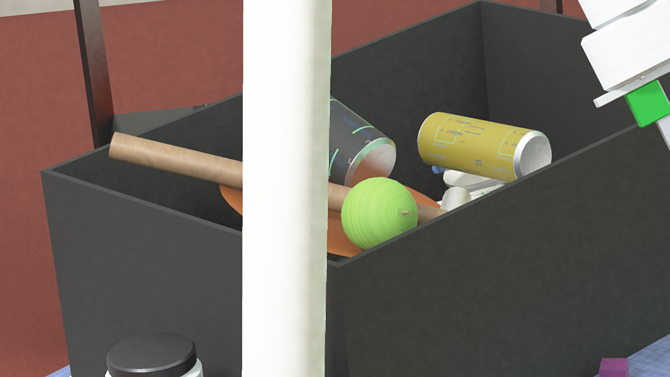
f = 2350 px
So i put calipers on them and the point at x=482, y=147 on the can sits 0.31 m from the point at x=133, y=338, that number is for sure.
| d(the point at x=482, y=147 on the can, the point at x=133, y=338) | 0.31 m |
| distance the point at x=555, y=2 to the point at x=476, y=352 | 1.15 m |
